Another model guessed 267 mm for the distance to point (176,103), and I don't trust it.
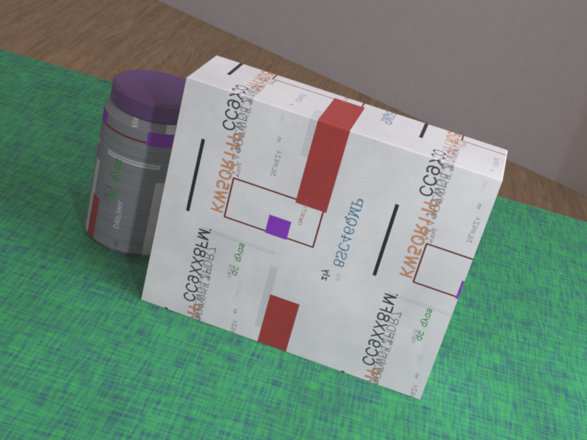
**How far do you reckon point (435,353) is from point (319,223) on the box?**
Estimated: 114 mm.

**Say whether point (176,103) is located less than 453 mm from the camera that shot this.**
No.

